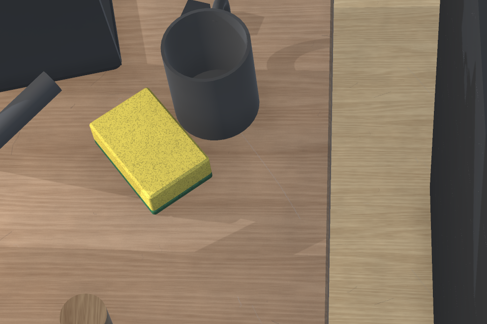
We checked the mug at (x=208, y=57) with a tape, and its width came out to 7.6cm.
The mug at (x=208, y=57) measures 7.6cm across.
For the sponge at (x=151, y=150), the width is 6.9cm.
